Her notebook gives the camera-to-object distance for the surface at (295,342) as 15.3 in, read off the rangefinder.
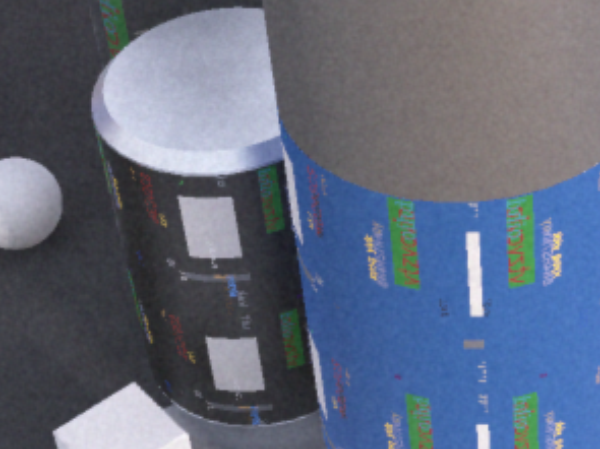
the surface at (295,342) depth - 15.3 in
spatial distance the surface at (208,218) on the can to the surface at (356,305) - 2.4 in
